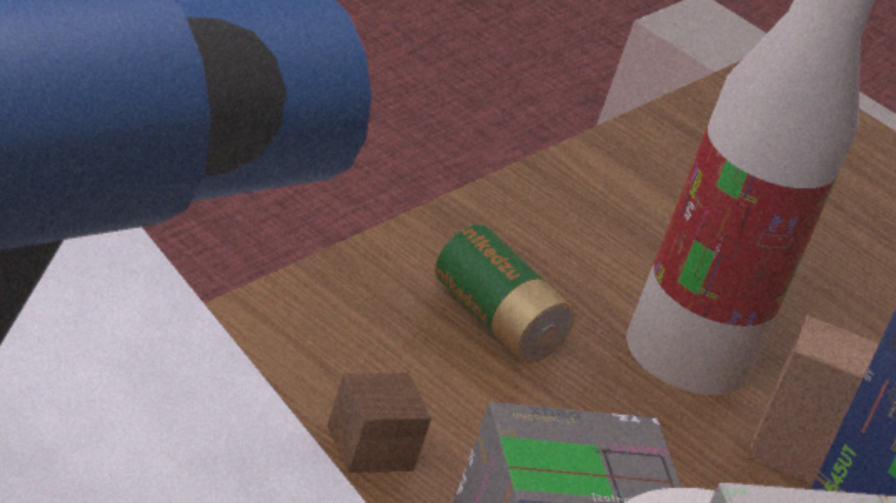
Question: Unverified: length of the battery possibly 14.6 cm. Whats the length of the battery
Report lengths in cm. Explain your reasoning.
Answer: Depth ≈ 111.8 cm
Edges: (451, 239), (558, 346)
Span in pixels = √((558 − 451)² + (346 − 239)²) = 151 px
Focal length ≈ 2500 px
Physical span = depth × span in pixels / focal length = 111.8 × 151 / 2500 = 6.8 cm
